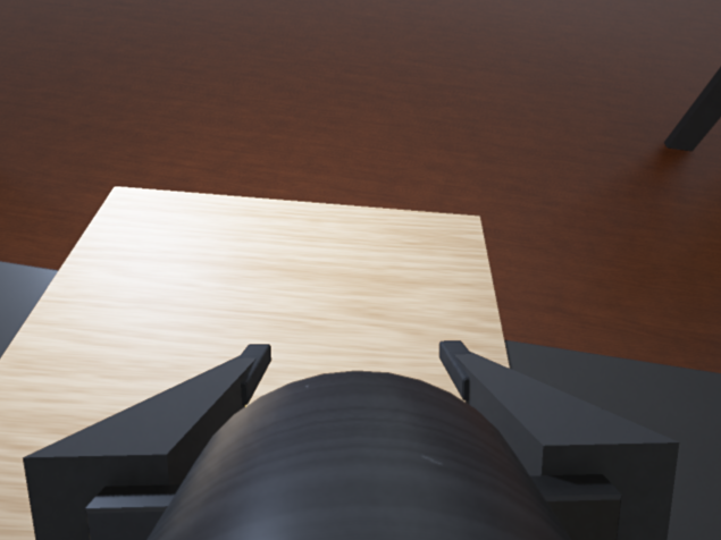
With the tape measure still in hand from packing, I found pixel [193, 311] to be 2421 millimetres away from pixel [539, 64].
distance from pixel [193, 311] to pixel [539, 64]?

2421 millimetres

